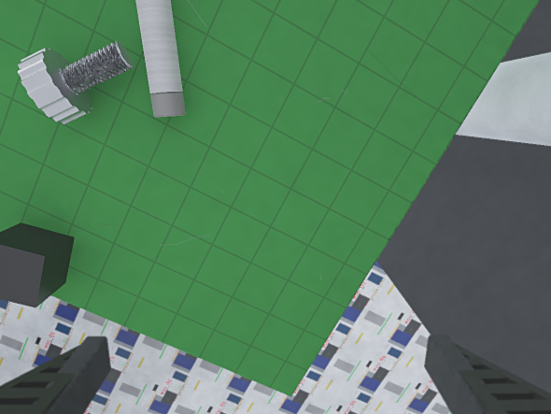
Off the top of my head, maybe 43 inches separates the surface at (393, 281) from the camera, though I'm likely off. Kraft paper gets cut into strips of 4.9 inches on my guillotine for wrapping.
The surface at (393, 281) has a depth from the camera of 32 inches.
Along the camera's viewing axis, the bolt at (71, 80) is 8 inches out.
